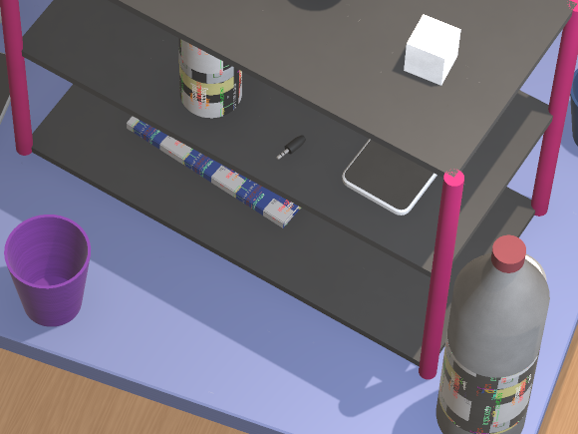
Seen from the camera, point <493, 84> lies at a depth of 8ft.
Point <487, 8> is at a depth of 8.2ft.
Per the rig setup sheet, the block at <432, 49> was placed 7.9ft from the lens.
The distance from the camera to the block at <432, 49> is 7.9ft.
